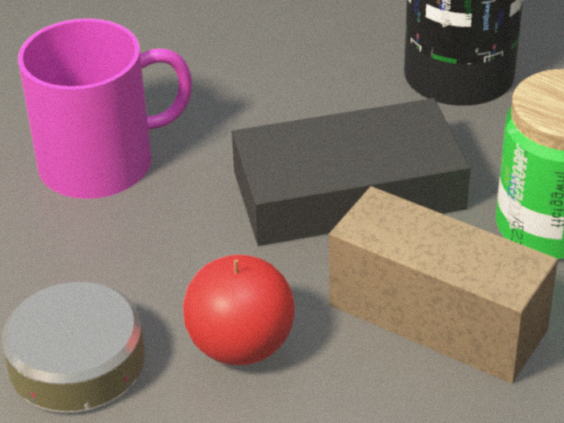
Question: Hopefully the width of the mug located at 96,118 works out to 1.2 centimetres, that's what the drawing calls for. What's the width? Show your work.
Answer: Depth: about 99.9 cm
Edge pixels: (29, 118), (191, 89)
Size in pixels = sqrt((191 - 29)^2 + (118 - 89)^2) = 165 px
Focal length: about 1410 px
Physical size = depth * size in pixels / focal length = 99.9 * 165 / 1410 = 11.7 cm
